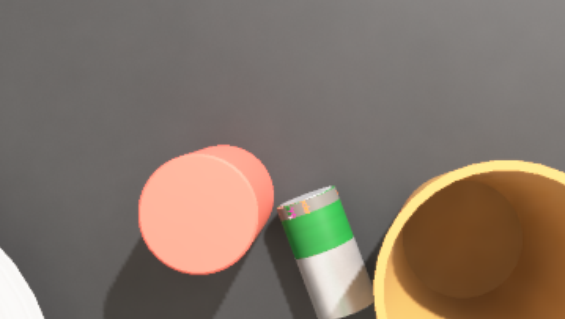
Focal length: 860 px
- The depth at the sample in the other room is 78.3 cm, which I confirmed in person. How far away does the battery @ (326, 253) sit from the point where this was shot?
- The depth is 34.5 cm.
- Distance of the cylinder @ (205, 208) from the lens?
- Estimated at 30.9 cm.
